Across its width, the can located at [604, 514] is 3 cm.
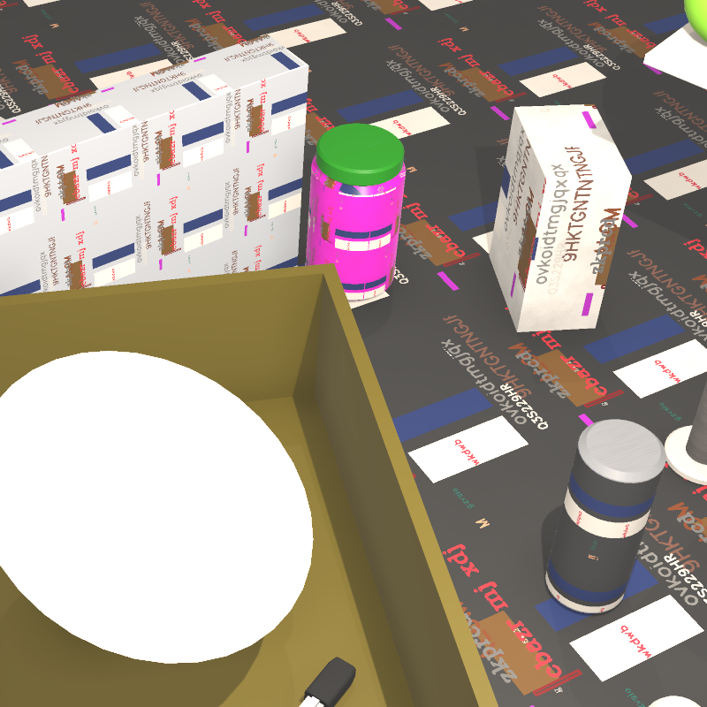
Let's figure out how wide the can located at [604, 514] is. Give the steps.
Actual span ≈ 3.0 cm (given)
Answer: 3.0 cm
